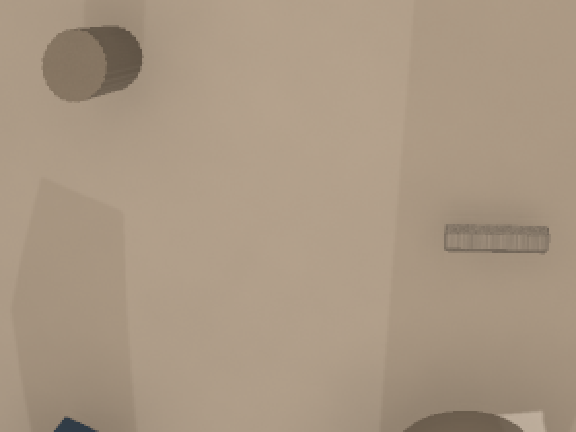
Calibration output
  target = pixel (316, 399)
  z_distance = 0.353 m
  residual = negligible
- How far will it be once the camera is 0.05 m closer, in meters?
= 0.303
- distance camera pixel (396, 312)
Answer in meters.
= 0.336
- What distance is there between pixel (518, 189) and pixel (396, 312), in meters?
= 0.075
